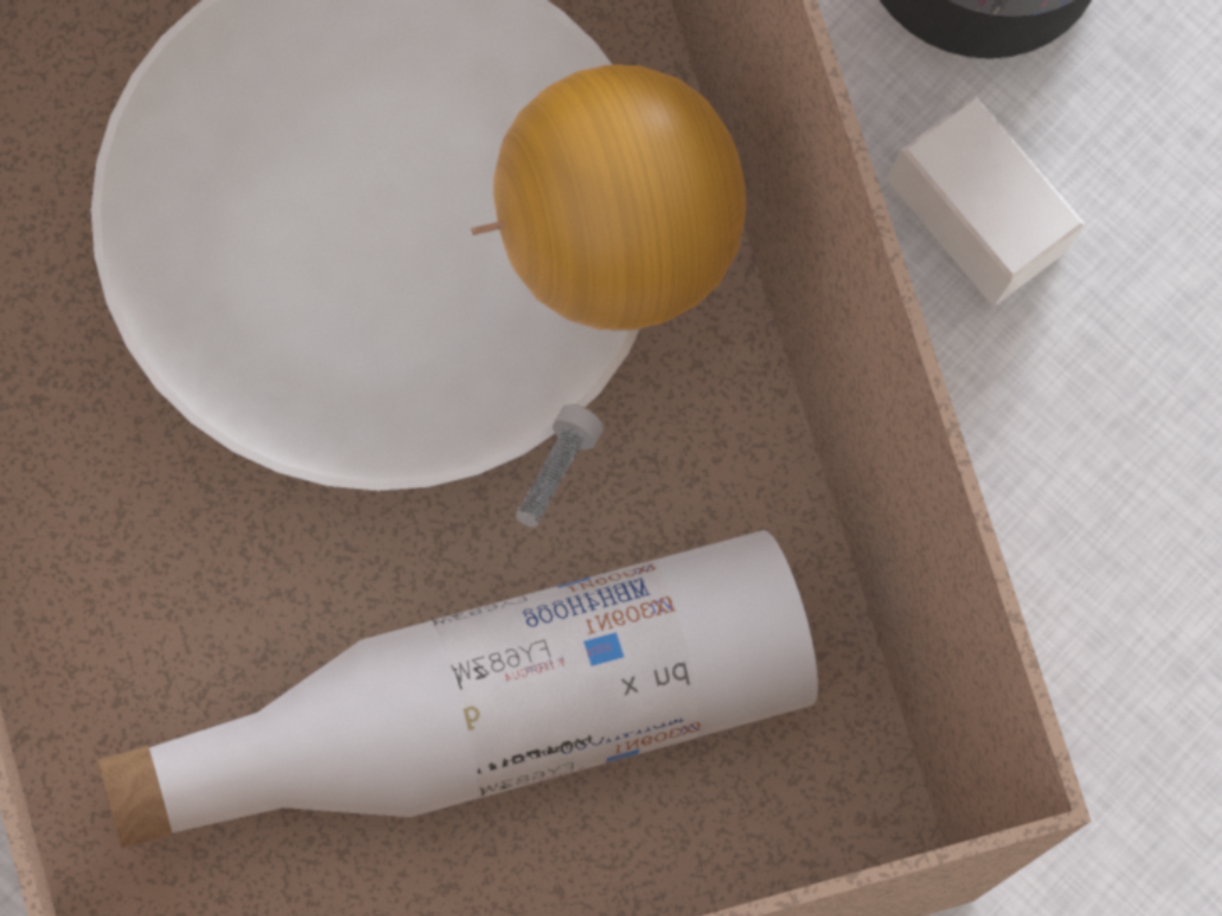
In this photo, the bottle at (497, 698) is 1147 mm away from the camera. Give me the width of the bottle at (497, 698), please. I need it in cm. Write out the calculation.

Distance ≈ 114.7 cm, as given
Edges: (433, 620), (481, 797)
Apparent size = sqrt((481 - 433)^2 + (797 - 620)^2) = 183 px
Focal length ≈ 3510 px
Real size = distance * apparent size / focal length = 114.7 * 183 / 3510 = 6.0 cm
